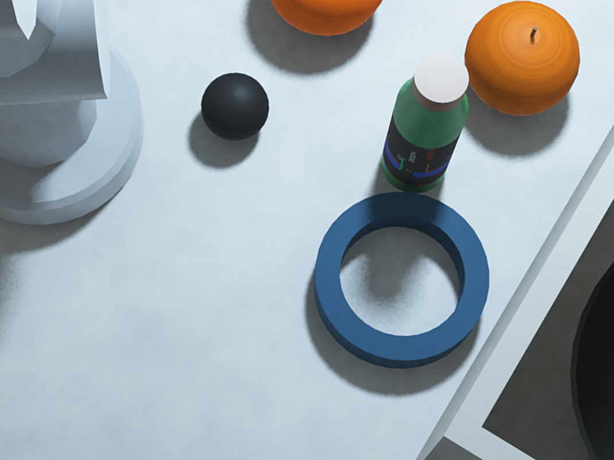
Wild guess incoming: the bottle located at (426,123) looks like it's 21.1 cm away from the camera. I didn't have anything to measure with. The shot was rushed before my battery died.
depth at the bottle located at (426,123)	78.8 cm.
